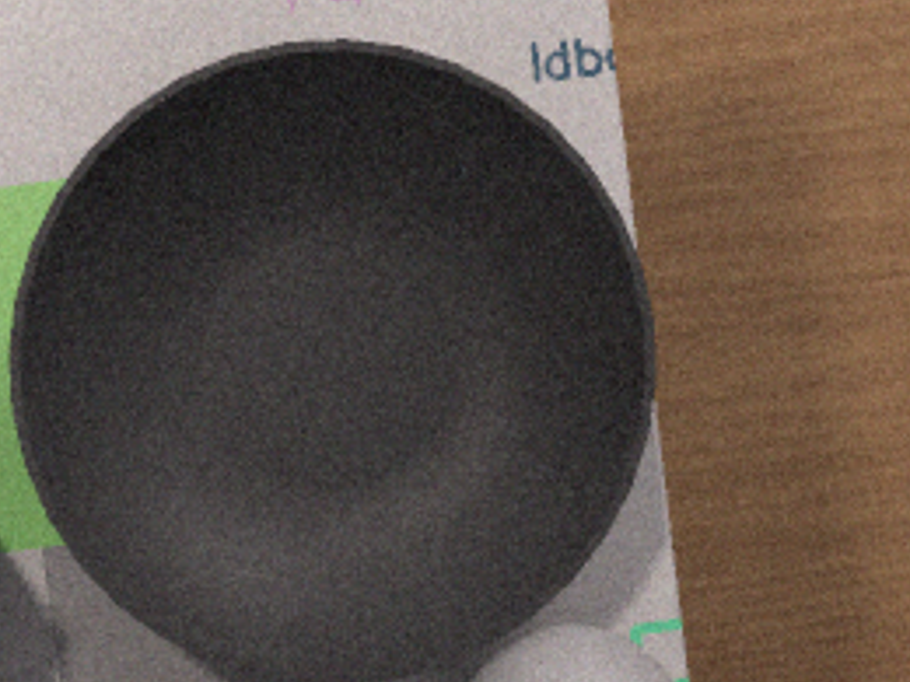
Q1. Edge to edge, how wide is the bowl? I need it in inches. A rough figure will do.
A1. 7 inches

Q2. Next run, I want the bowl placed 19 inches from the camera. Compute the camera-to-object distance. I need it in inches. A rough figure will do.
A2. 20 inches

